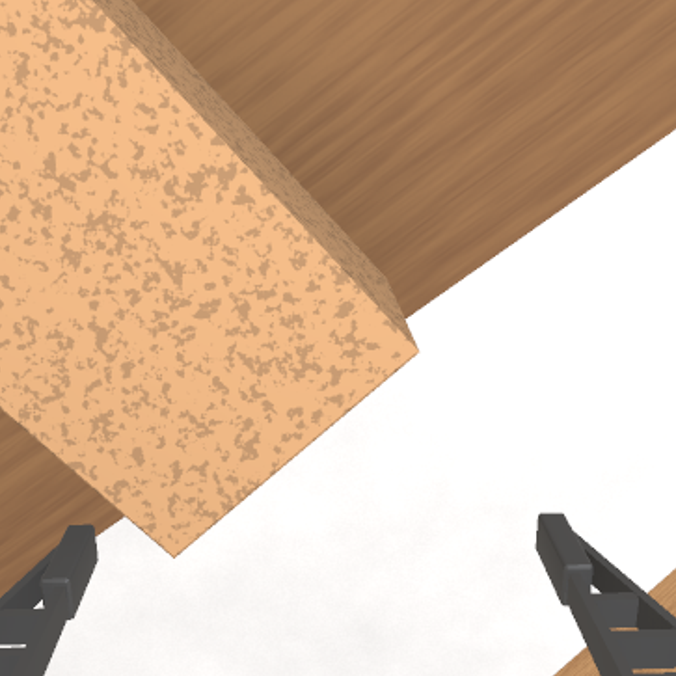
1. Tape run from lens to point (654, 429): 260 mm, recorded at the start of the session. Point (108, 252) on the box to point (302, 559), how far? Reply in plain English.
The vector from point (108, 252) on the box to point (302, 559) has a length of 141 mm.
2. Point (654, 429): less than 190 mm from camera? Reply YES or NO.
NO
